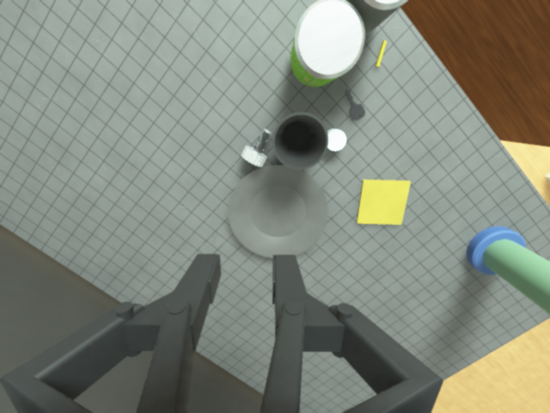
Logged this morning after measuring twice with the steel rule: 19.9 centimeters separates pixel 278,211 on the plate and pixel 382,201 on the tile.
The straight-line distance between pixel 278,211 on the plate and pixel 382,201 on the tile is 19.9 centimeters.
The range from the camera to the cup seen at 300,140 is 45.3 centimeters.
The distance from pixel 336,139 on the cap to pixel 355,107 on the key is 6.2 centimeters.
